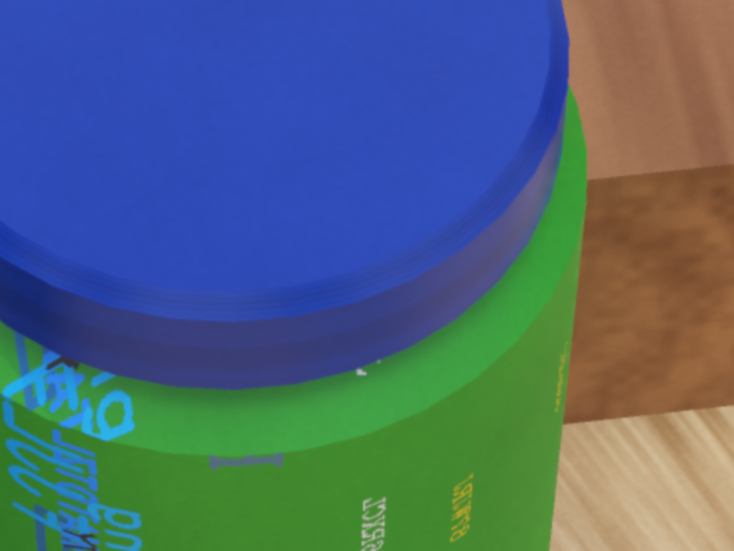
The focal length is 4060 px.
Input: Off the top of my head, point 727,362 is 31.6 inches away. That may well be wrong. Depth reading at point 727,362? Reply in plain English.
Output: The range from the camera to point 727,362 is 21.4 inches.
